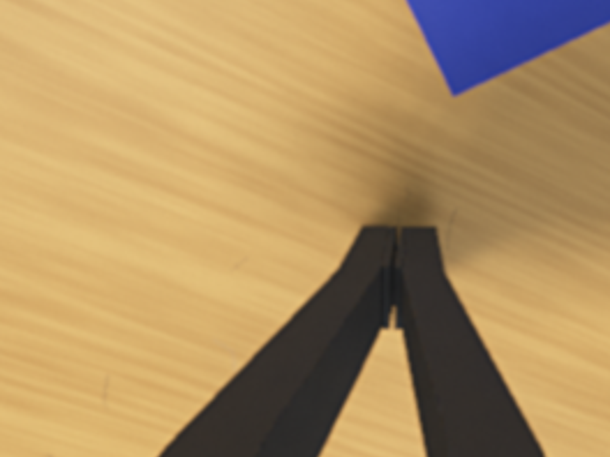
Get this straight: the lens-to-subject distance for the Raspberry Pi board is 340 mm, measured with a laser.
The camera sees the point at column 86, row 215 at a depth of 166 mm.
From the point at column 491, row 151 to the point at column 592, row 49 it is 32 mm.
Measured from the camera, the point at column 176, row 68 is 147 mm away.
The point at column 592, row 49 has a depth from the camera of 135 mm.
